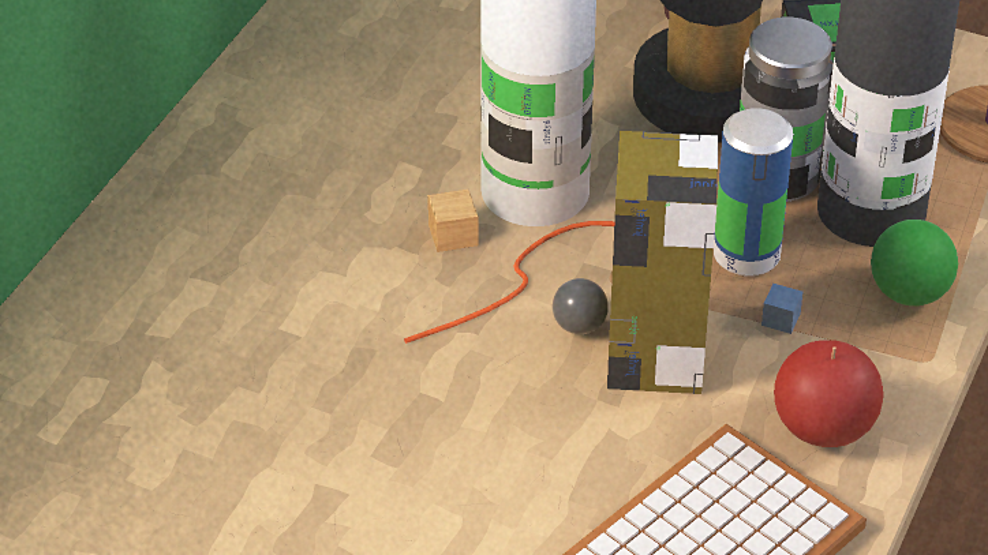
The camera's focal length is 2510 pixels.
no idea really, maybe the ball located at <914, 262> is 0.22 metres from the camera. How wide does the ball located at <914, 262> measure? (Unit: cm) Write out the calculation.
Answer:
Depth ≈ 191.8 cm
Edges: (871, 263), (957, 263)
Apparent size = 957 − 871 = 86 px
Real size = depth × apparent size / focal length = 191.8 × 86 / 2510 = 6.6 cm
